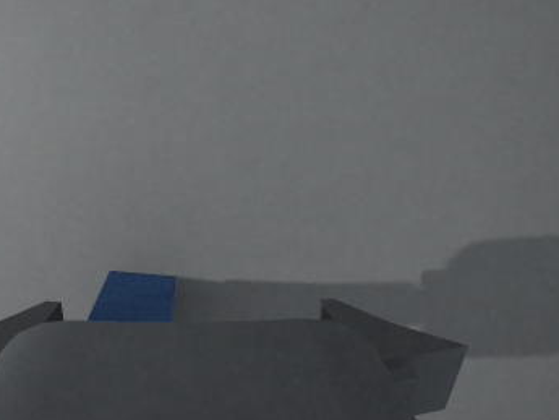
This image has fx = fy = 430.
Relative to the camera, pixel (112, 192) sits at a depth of 15.3 cm.
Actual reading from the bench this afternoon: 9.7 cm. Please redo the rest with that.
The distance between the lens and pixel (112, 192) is 9.7 cm.
